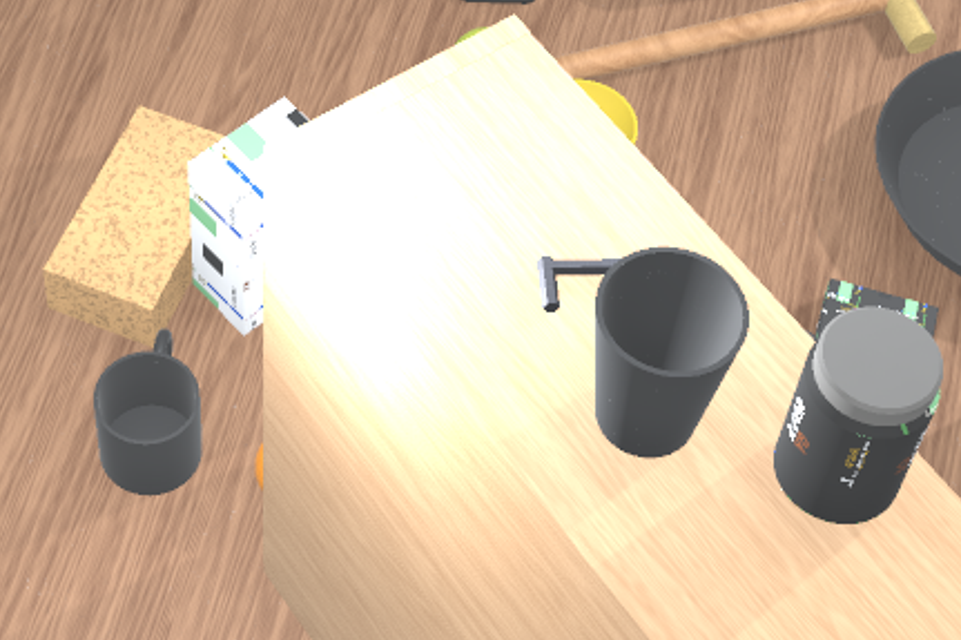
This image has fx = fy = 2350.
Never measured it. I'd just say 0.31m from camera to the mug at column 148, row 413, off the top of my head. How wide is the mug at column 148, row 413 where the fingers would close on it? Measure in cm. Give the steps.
Distance from the camera ≈ 176.3 cm
Edges: (94, 414), (199, 409)
Apparent size = √((199 - 94)² + (414 - 409)²) = 105 px
Physical size = distance from the camera · apparent size / focal length = 176.3 · 105 / 2350 = 7.9 cm
